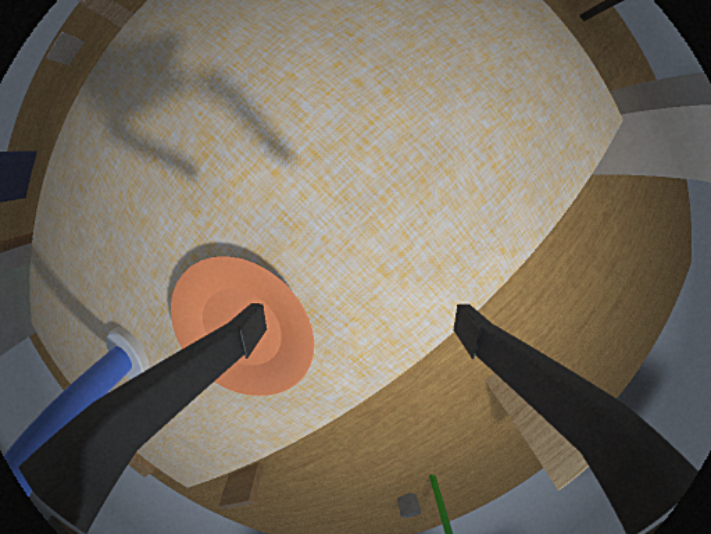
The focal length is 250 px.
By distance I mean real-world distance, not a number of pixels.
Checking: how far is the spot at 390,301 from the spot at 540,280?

146 centimetres

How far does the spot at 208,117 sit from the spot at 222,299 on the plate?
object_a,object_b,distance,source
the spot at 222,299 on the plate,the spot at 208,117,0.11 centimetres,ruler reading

I think there's been a mix-up: it looks like 20 centimetres, not 0.11 centimetres.

